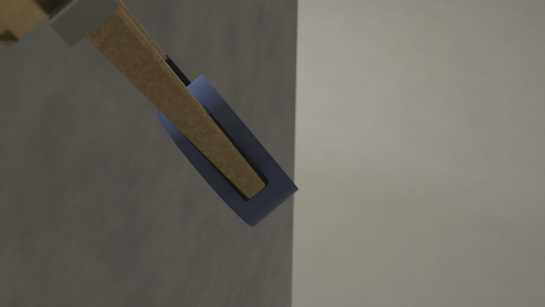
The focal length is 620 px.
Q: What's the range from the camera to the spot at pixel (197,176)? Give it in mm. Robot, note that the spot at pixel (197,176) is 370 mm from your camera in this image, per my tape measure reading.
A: 370 mm
